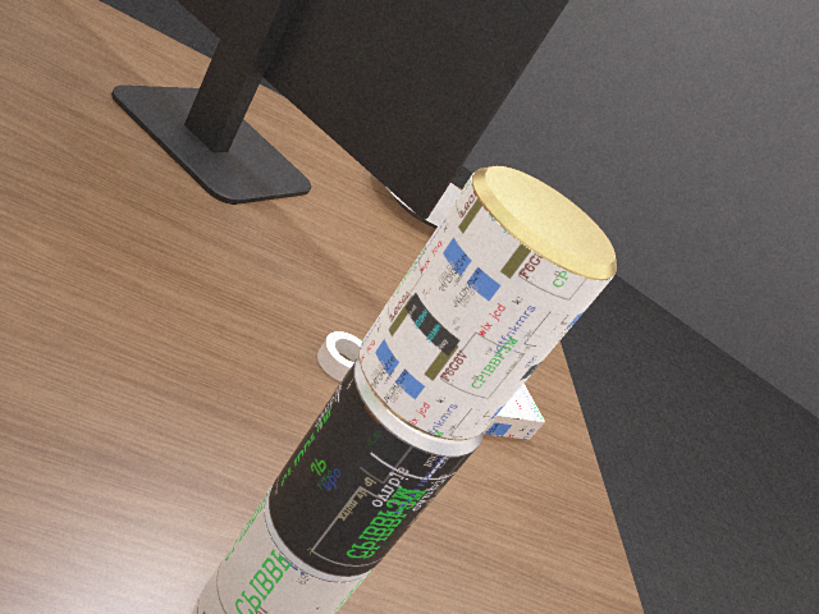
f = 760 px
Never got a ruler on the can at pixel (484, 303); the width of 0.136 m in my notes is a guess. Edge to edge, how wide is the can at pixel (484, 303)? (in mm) 71 millimetres
